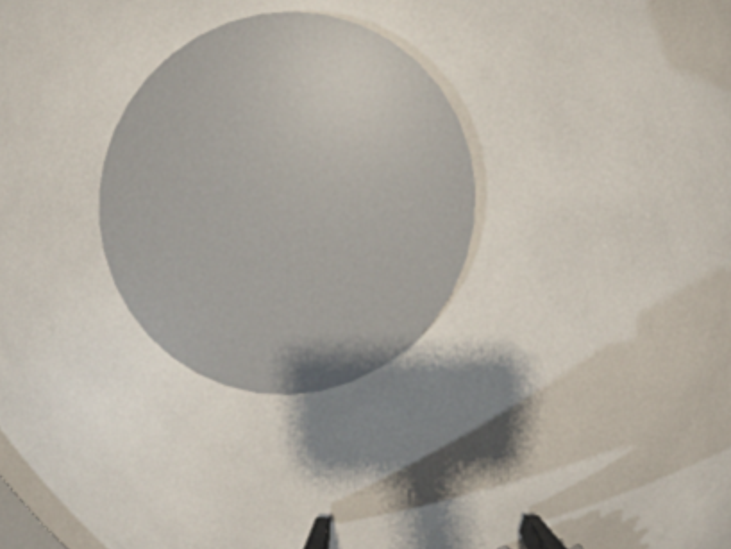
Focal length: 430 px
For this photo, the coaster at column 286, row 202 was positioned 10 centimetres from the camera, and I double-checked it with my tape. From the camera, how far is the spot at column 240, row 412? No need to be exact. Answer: about 11 centimetres
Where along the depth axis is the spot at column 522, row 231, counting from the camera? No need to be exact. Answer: about 10 centimetres
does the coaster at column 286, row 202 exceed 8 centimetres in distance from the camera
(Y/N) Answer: Y
